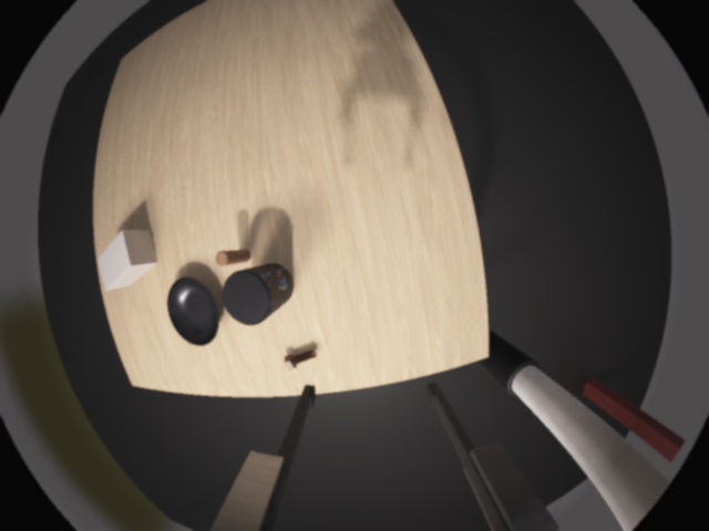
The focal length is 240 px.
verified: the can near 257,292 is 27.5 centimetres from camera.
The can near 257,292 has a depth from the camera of 27.5 centimetres.
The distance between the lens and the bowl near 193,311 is 39.1 centimetres.
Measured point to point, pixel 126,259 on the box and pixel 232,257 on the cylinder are 25.6 centimetres apart.
